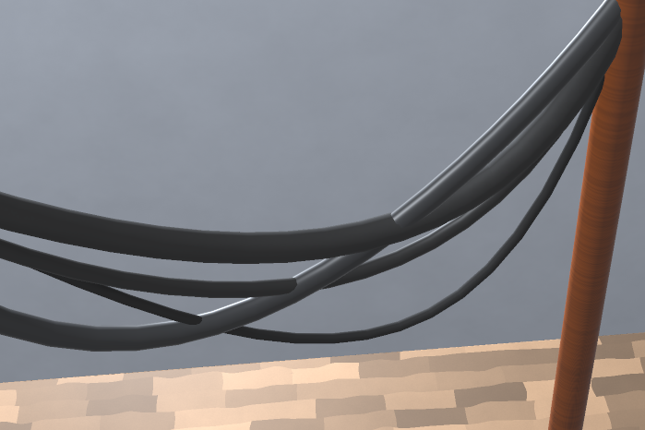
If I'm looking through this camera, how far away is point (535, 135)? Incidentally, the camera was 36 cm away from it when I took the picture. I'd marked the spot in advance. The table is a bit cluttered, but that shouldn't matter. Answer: 36 cm
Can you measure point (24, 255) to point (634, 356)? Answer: around 51 cm
